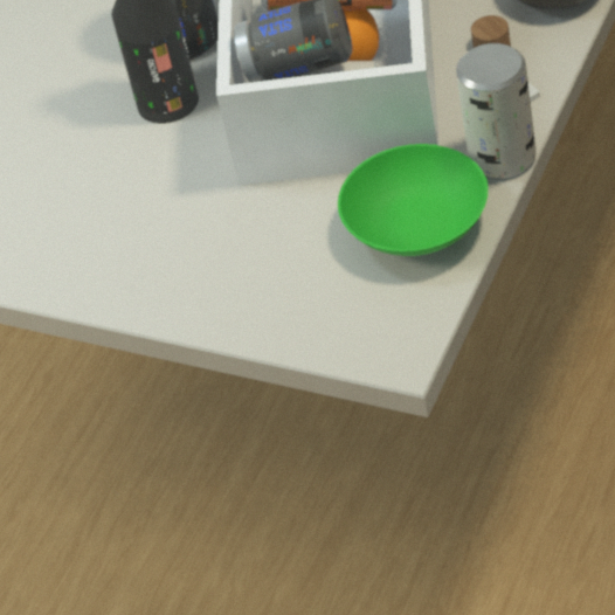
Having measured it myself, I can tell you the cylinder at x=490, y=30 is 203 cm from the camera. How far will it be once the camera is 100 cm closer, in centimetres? 103 cm
